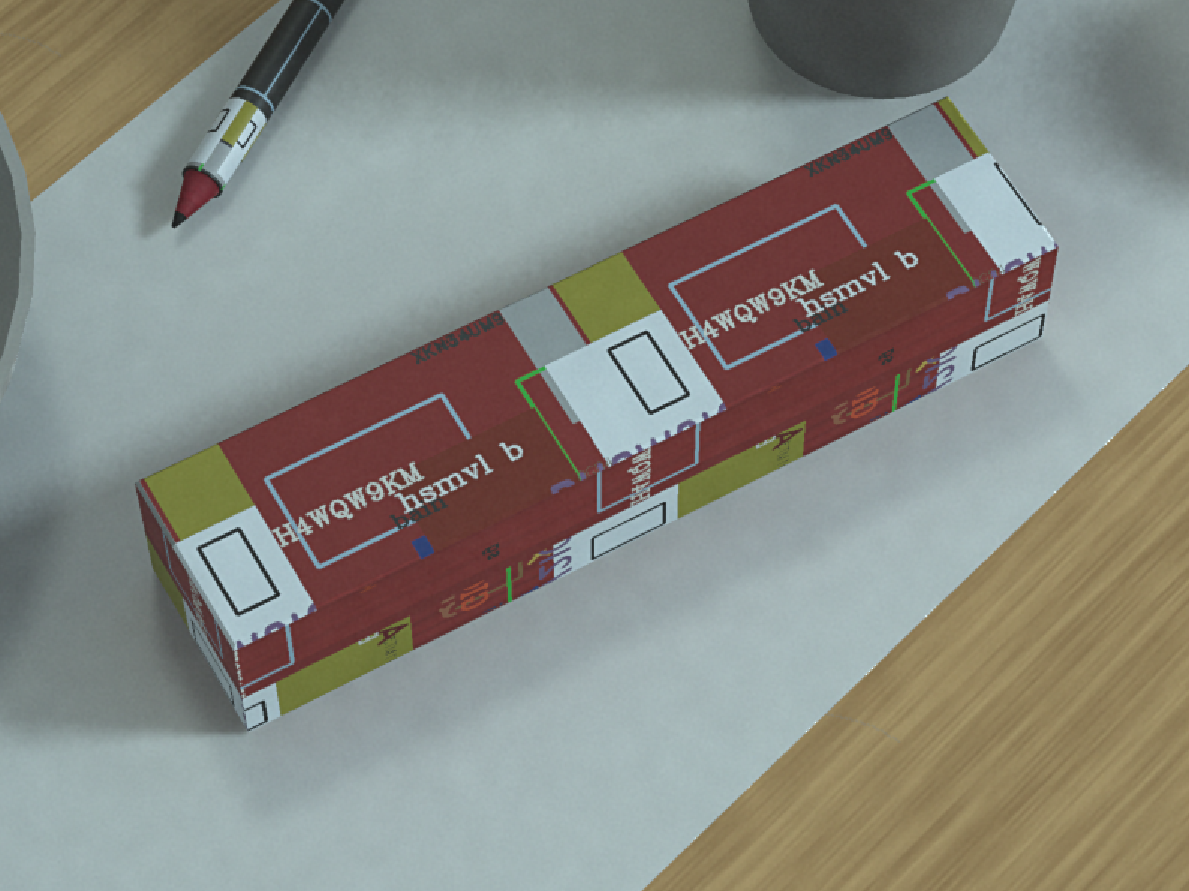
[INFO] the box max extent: 20.5 cm.
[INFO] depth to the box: 85.8 cm.
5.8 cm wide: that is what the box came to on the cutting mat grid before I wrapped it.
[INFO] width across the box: 5.8 cm.
